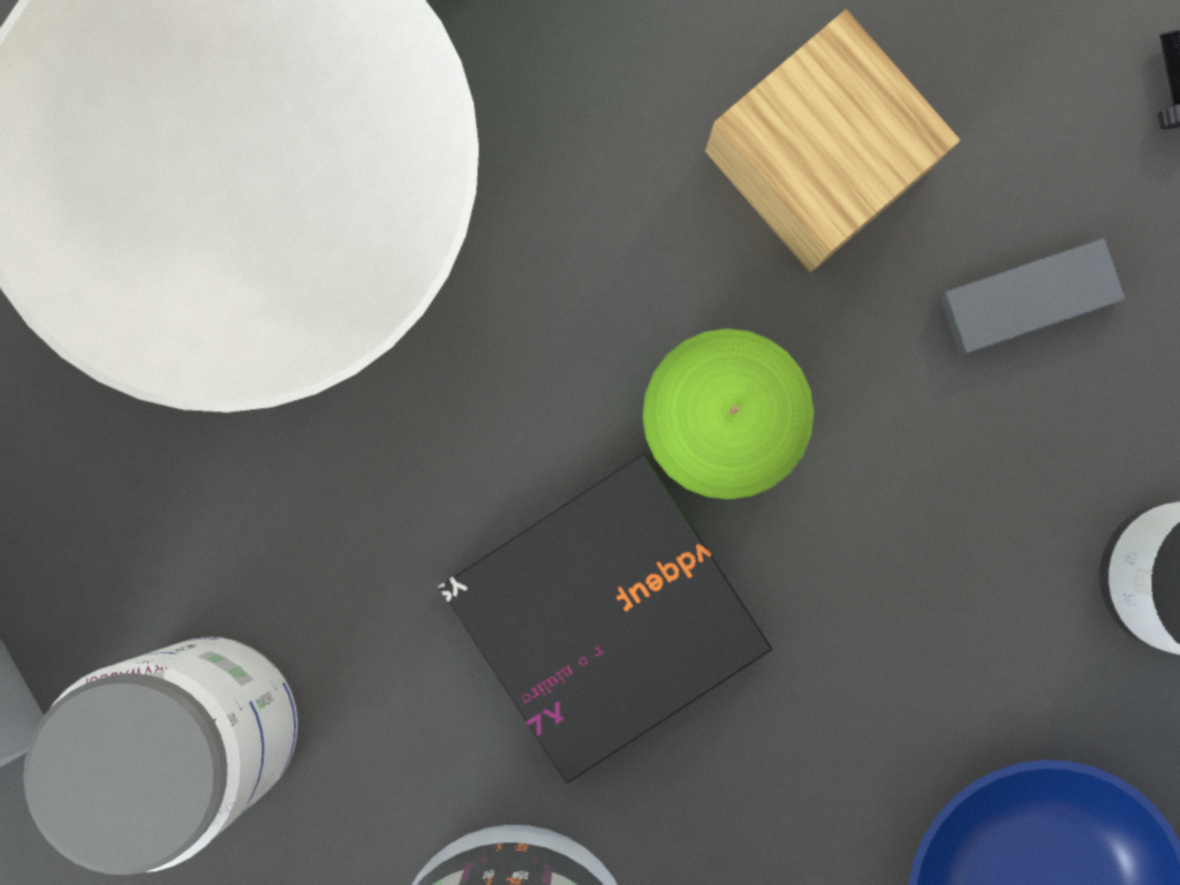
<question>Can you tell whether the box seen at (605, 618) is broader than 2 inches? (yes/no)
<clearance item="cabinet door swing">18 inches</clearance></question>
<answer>Yes</answer>
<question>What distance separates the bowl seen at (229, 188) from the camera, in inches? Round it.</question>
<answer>31 inches</answer>
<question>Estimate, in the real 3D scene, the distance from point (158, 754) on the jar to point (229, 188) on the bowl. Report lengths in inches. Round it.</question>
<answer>9 inches</answer>
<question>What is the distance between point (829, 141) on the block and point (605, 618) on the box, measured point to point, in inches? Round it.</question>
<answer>7 inches</answer>
